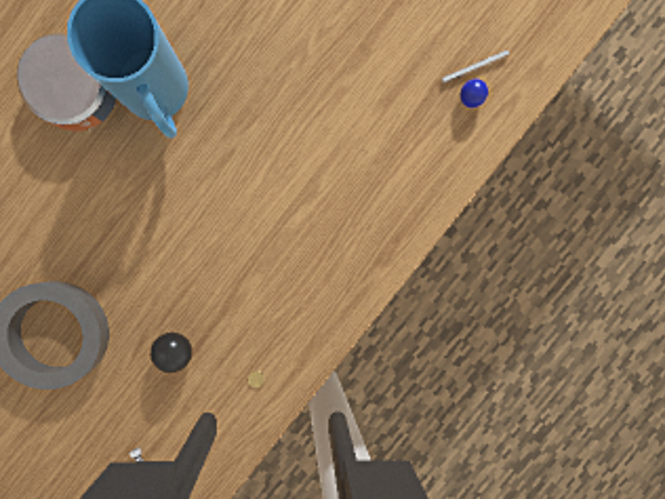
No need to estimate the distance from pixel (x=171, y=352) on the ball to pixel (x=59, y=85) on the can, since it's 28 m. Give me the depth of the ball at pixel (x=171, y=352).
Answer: About 43 centimetres
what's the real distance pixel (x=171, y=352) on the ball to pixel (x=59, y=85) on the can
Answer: About 28 centimetres, going by the photo. Is 28 m a typo?
